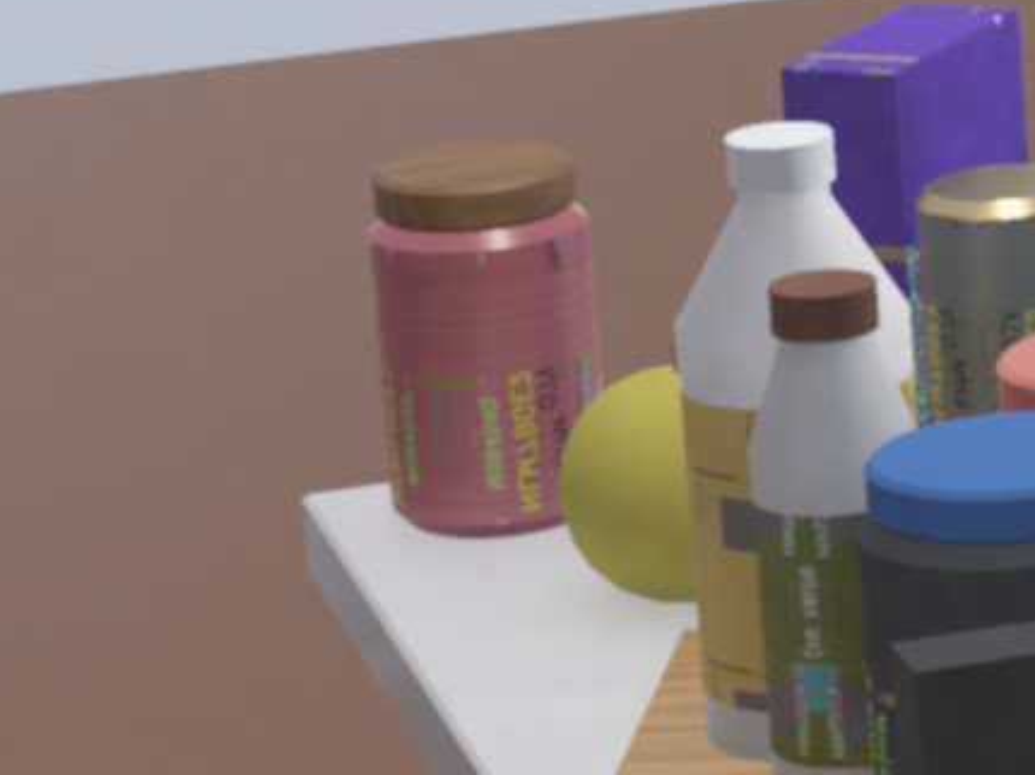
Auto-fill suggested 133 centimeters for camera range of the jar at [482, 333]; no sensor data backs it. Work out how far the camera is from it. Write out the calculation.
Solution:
True span ≈ 12.7 cm
Edge pixels: (471, 142), (502, 538)
Apparent span = sqrt((502 - 471)^2 + (538 - 142)^2) = 397 px
Focal length ≈ 6490 px
Depth = focal length * true span / apparent span = 6490 * 12.7 / 397 = 207.6 cm
